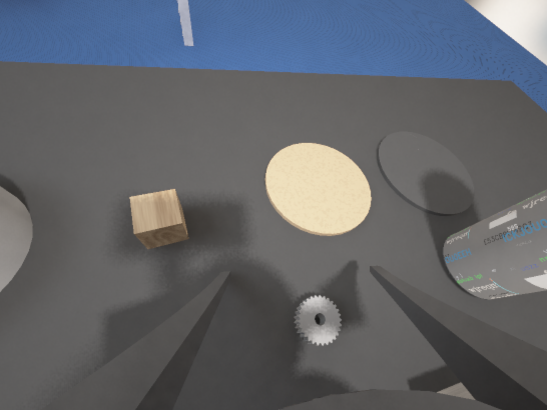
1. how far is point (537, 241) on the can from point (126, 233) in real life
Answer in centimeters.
23.8
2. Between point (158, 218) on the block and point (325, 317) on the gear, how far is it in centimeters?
11.2
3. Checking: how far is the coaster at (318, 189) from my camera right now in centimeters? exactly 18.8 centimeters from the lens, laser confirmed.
18.8
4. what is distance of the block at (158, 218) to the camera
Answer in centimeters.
13.4
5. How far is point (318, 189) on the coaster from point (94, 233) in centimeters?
15.4
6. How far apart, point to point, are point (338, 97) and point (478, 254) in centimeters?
20.8
